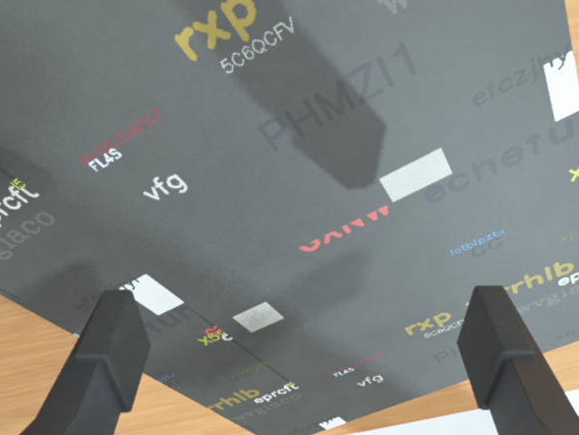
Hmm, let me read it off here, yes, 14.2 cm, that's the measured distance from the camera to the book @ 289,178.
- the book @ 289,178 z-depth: 14.2 cm
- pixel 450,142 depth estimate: 13.8 cm
